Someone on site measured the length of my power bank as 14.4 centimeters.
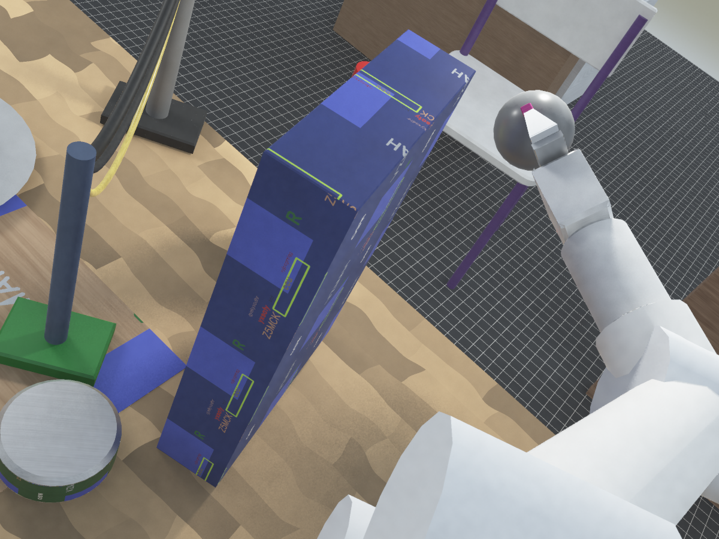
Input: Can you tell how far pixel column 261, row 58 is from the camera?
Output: 266.1 centimeters
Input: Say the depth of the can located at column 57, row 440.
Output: 51.6 centimeters
